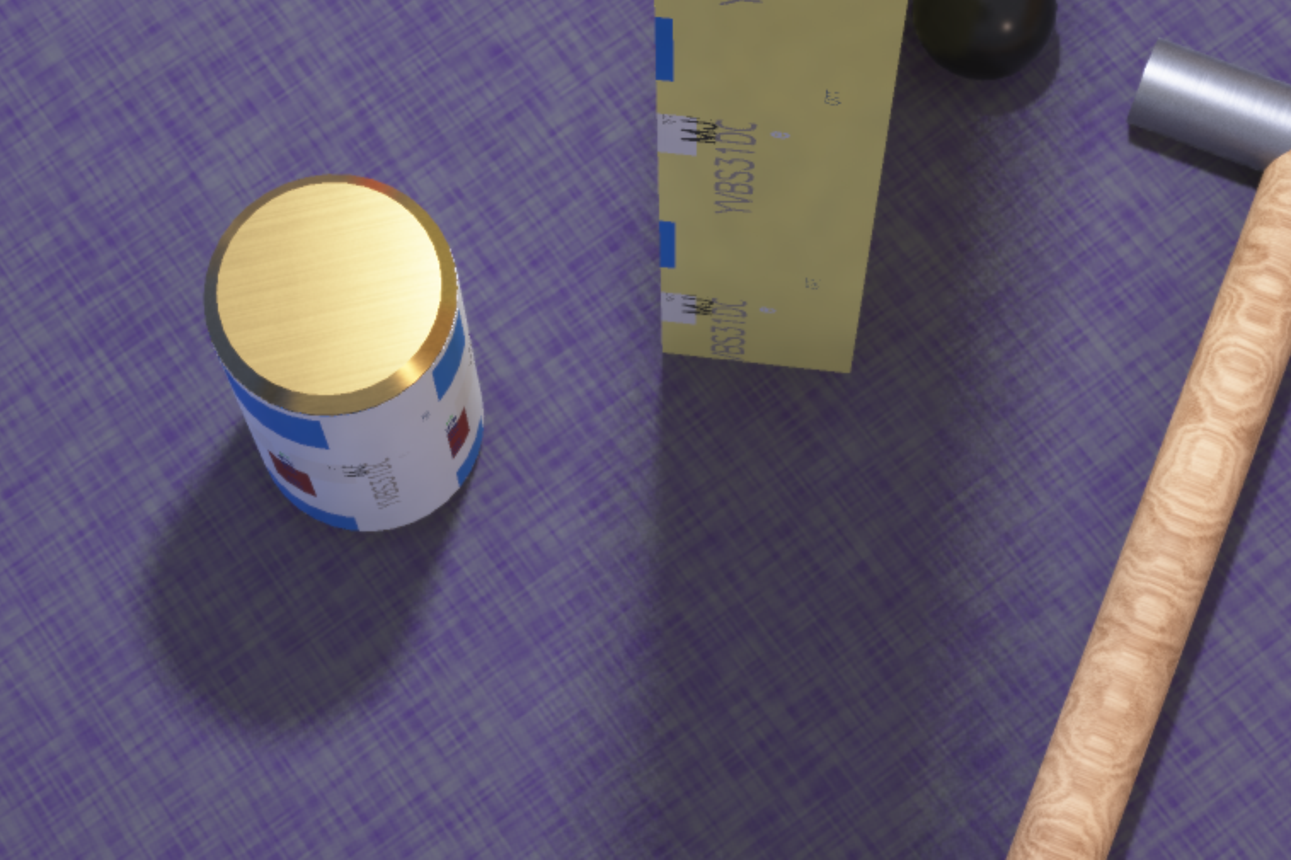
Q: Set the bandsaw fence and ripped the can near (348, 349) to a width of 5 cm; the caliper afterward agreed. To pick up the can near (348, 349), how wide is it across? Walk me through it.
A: Physical size = 5.0 cm (from the question)
There's nothing to calculate: the width is 5.0 cm.
